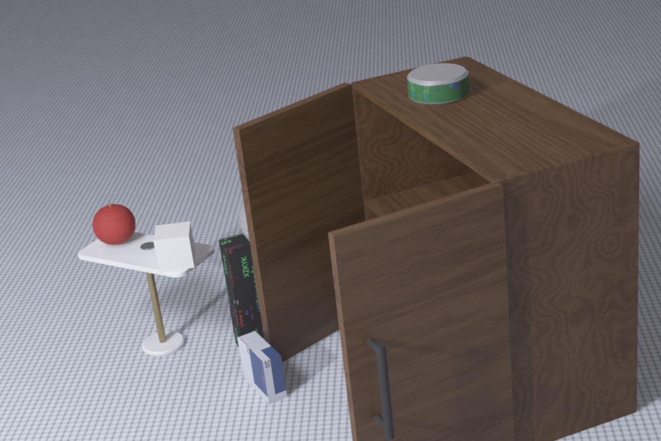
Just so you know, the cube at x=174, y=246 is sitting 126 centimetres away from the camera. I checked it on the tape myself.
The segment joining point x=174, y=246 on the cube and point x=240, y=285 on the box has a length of 10 centimetres.
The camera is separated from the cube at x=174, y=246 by 126 centimetres.
